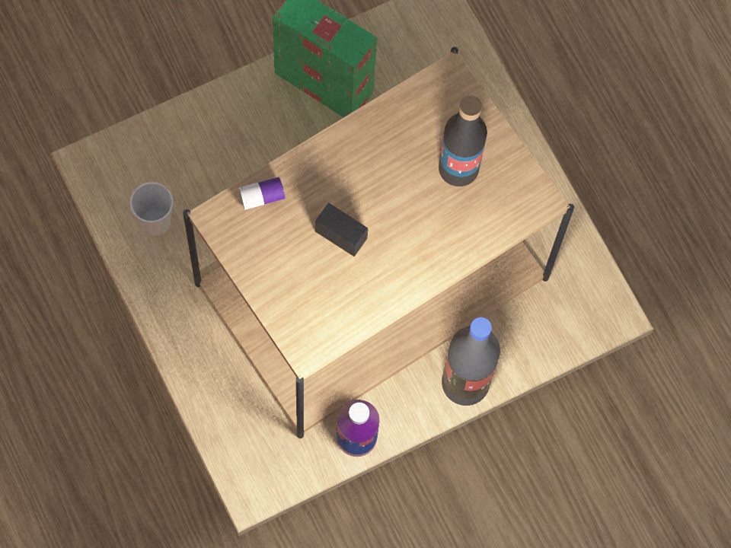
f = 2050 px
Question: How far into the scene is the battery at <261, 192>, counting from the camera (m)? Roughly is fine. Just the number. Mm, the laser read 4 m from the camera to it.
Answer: 4

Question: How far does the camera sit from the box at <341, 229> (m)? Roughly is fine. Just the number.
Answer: 4

